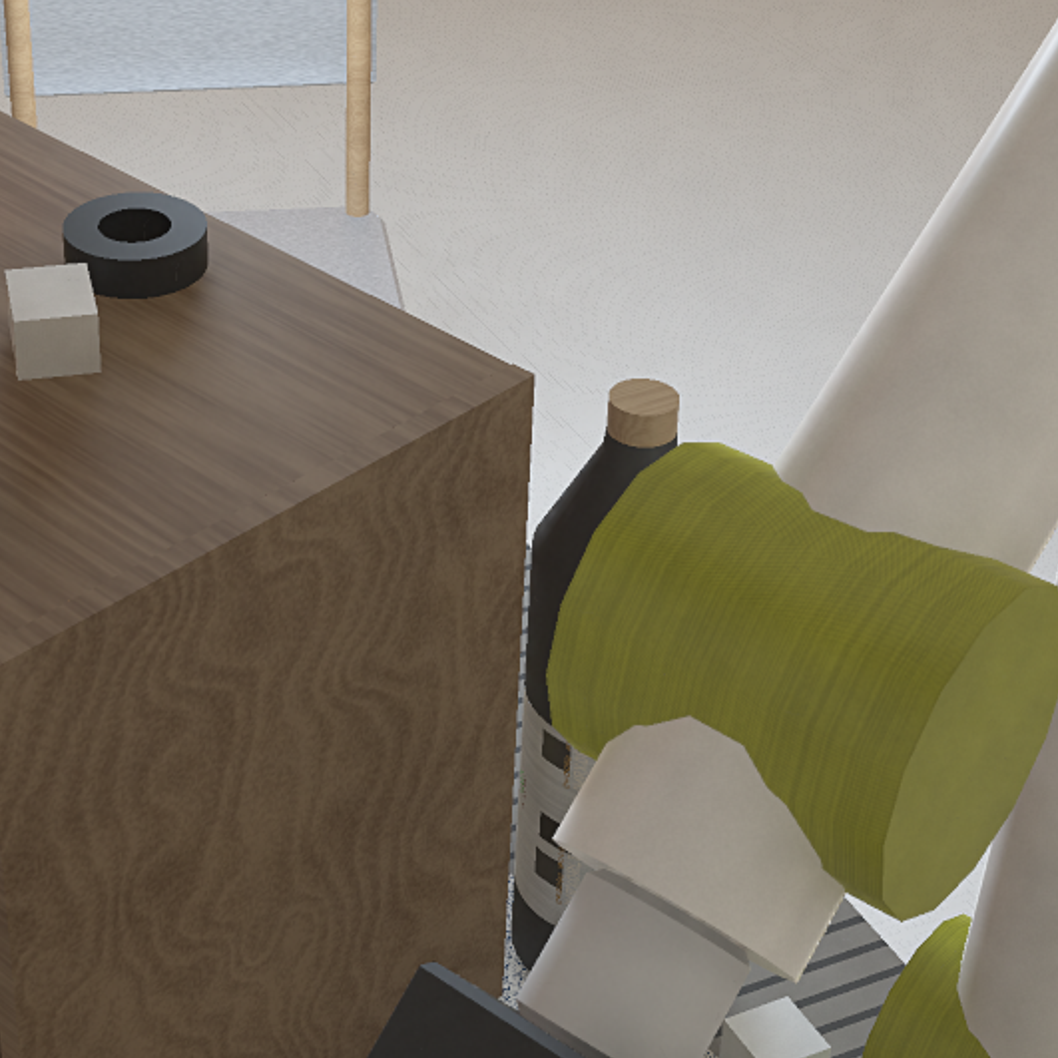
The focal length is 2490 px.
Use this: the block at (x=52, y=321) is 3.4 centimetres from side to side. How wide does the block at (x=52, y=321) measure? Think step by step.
Physical size: about 3.4 cm (as stated)
No estimate is needed, so the answer is 3.4 cm.
